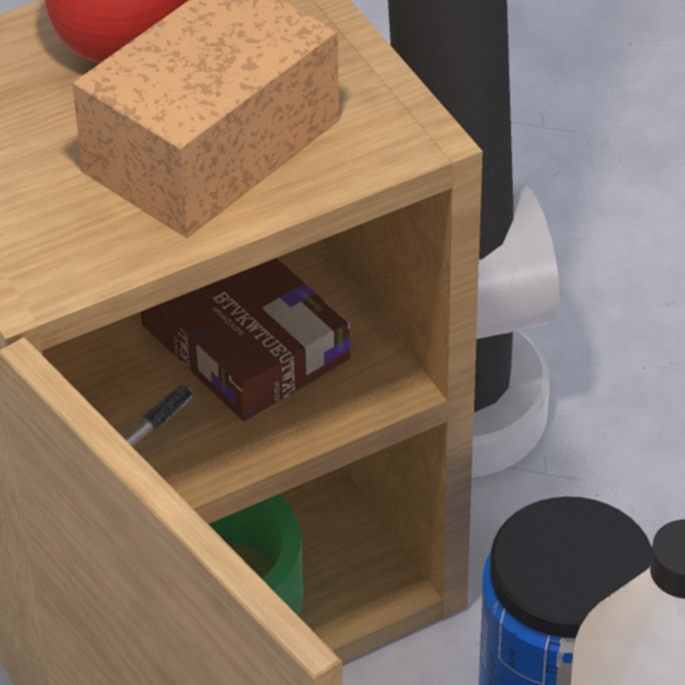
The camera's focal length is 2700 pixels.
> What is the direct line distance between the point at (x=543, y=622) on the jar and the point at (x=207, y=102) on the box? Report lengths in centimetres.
It comes to 31 cm.
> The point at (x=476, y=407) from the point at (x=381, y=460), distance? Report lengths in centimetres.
approx 8.9 cm
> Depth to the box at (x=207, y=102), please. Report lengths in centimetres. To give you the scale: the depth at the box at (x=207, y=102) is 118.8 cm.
No need to estimate: it's 118.8 cm.
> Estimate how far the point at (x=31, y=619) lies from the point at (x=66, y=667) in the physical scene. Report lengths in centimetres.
I get 5.6 cm.
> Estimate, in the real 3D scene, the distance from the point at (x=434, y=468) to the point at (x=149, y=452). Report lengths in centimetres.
Straight line: 16.2 cm.
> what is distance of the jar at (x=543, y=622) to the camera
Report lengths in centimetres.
Depth: 130.6 cm.
